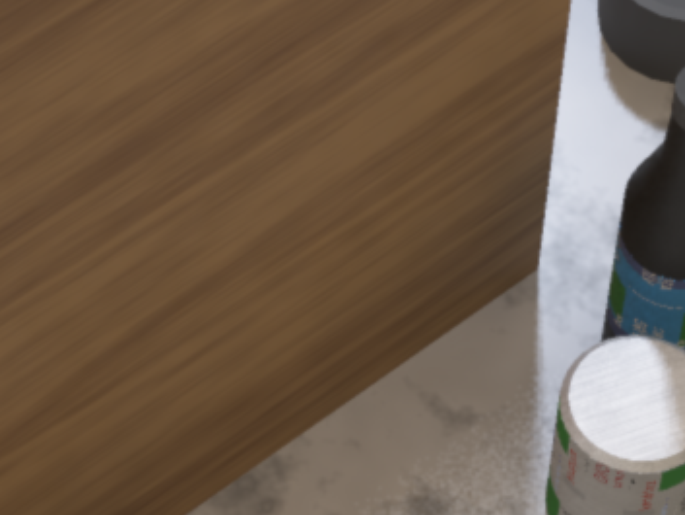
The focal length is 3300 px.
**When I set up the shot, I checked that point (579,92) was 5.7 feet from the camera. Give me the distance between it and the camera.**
5.7 feet.

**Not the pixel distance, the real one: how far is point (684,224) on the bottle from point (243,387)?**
0.7 feet.

